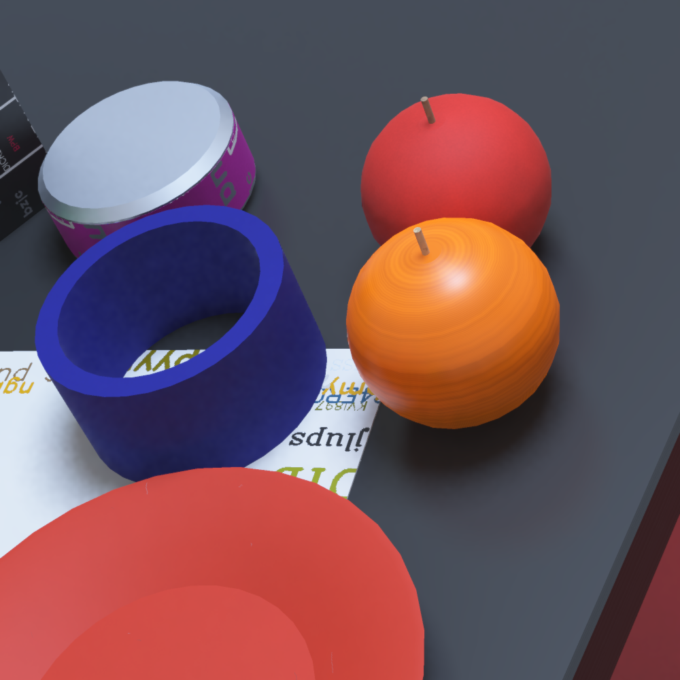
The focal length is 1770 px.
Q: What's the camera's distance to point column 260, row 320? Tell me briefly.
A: I'd say 593 millimeters.
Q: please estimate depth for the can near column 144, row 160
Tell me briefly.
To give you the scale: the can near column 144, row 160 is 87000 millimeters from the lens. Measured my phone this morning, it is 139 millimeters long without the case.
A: 87000 millimeters can't be right. It looks like about 702 millimeters.
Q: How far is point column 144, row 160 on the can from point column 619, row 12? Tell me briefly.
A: 205 millimeters or so.
